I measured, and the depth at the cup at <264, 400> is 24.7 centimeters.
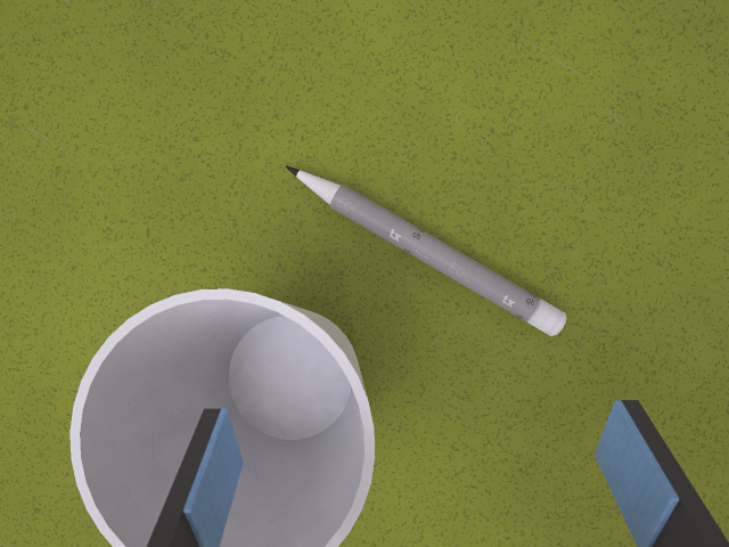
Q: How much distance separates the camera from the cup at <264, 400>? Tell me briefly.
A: 24.7 centimeters.
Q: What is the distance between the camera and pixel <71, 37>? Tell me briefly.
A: 25.9 centimeters.
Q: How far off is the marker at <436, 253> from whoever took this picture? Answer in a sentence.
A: It's 22.6 centimeters away.
